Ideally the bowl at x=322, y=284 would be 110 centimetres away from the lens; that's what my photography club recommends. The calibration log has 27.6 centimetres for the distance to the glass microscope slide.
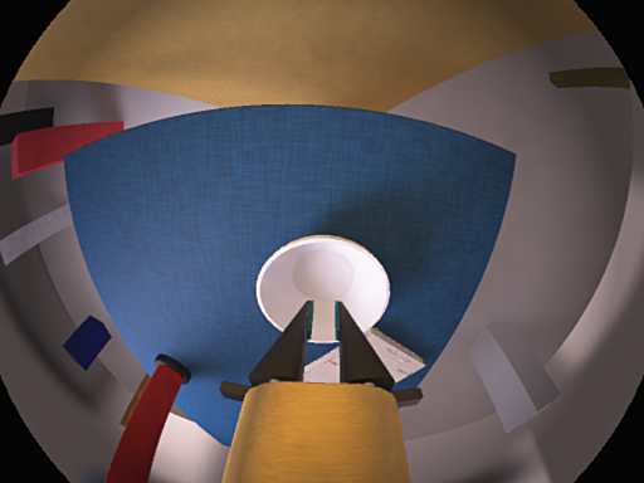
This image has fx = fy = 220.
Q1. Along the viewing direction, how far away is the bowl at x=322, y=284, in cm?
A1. about 22.7 centimeters

